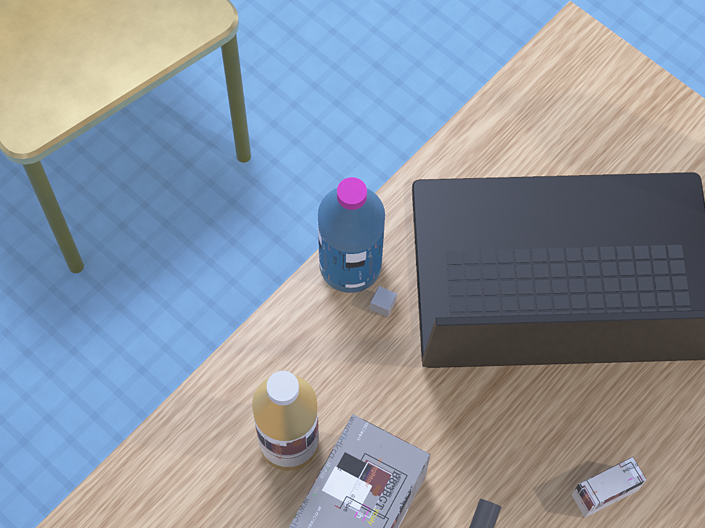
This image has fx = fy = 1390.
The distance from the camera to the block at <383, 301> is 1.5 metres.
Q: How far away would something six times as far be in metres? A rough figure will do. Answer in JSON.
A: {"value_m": 9}
